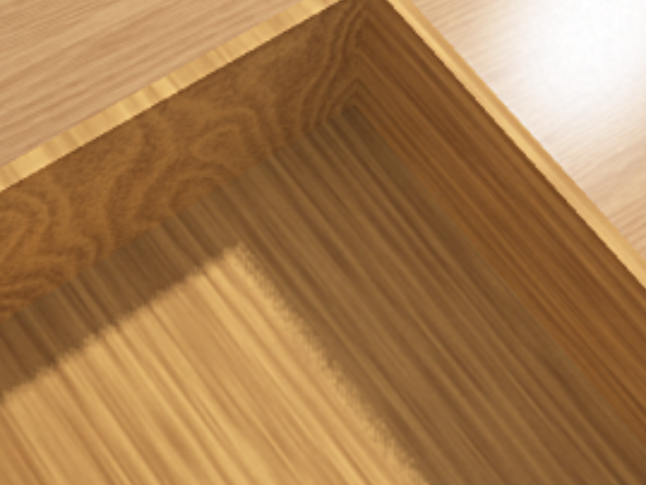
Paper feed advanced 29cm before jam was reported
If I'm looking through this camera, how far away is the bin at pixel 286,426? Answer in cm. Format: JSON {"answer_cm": 24.7}
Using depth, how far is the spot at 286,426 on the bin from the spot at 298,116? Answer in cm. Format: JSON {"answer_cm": 11.3}
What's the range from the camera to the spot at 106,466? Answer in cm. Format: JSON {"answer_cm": 24}
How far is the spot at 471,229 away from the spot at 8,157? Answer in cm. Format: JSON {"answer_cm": 17.4}
